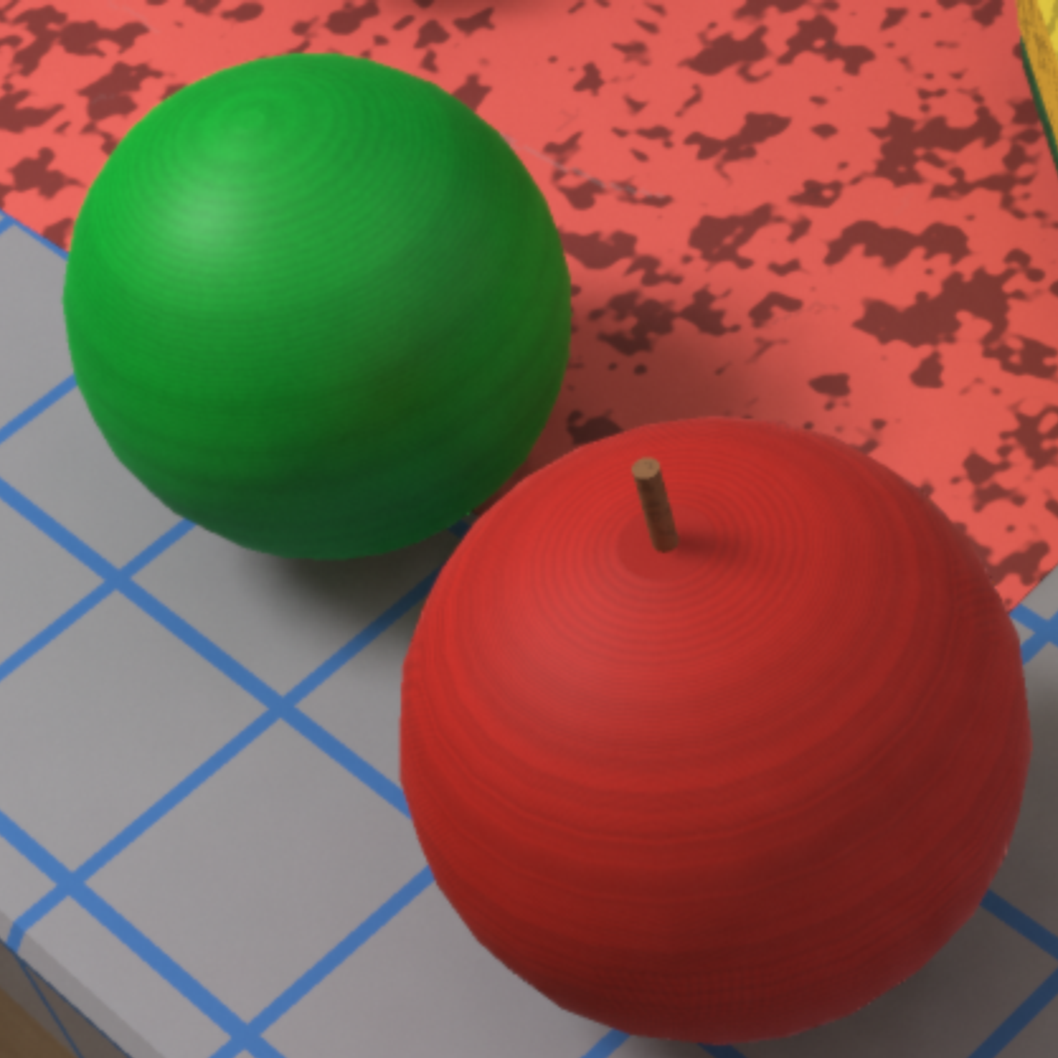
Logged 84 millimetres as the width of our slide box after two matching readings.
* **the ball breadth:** 55 millimetres
